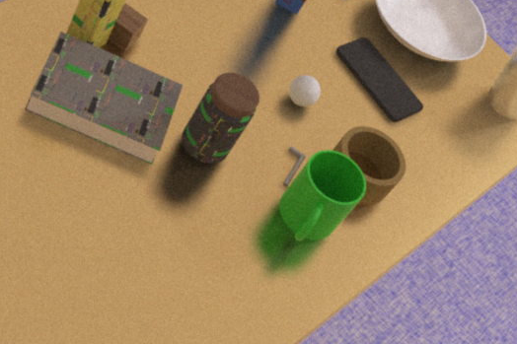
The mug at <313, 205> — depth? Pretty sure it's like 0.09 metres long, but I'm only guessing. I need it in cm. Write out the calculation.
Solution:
True span ≈ 11.3 cm
Endpoints: (292, 229), (351, 160)
Span in the image = √((351 − 292)² + (229 − 160)²) = 91 px
Focal length ≈ 1080 px
Depth = focal length × true span ÷ span in the image = 1080 × 11.3 ÷ 91 = 134.1 cm
